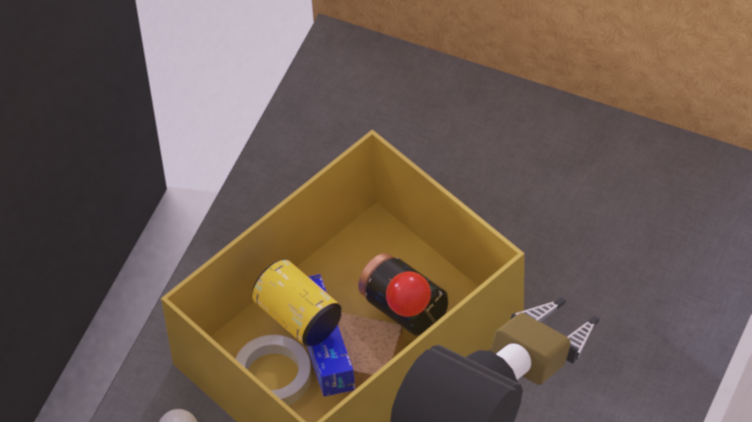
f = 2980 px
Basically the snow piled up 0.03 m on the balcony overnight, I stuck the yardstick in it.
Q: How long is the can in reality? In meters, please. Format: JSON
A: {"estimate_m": 0.13}
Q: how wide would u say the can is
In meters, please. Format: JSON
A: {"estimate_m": 0.07}
